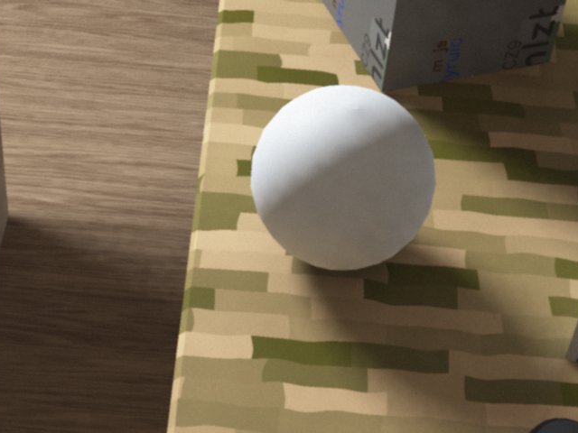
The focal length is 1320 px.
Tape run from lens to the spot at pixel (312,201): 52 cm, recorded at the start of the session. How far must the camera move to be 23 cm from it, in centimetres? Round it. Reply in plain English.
Going by the figure you gave, it's 29 cm.
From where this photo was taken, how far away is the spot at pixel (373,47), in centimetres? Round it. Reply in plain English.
66 cm.
